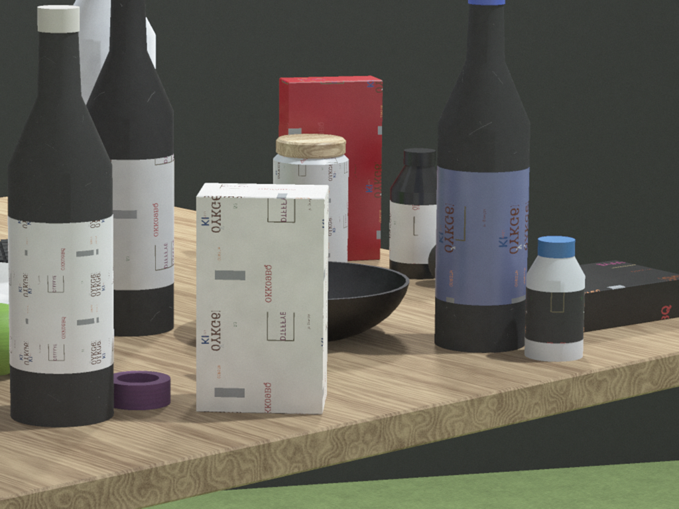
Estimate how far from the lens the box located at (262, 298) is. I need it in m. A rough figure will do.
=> 1.9 m.
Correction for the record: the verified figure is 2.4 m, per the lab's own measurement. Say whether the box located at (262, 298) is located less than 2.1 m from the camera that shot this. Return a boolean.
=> False
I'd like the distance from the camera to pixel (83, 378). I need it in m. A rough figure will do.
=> 2.4 m.
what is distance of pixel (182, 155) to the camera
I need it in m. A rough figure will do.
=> 5.9 m.
